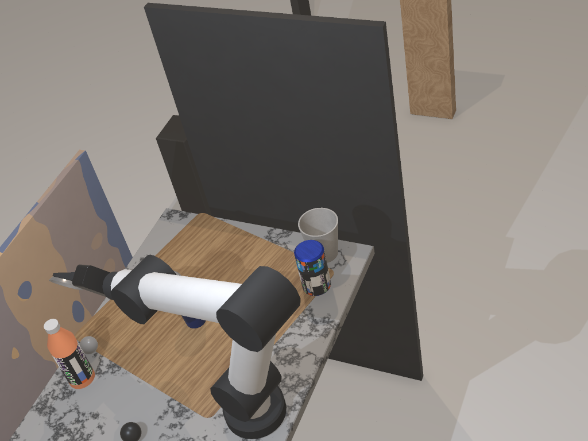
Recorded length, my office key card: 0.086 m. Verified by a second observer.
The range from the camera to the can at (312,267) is 1.89 m.
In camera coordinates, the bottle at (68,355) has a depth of 1.81 m.
